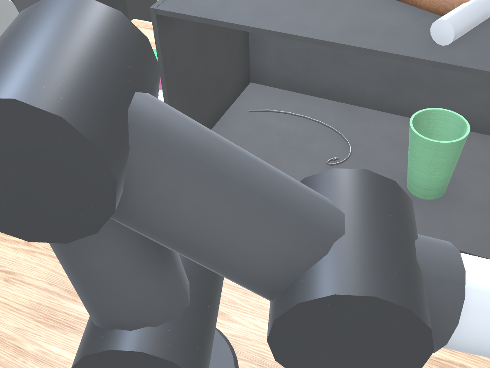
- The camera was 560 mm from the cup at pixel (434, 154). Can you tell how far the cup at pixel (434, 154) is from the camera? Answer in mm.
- 560 mm
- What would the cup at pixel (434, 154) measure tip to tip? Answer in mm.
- about 89 mm
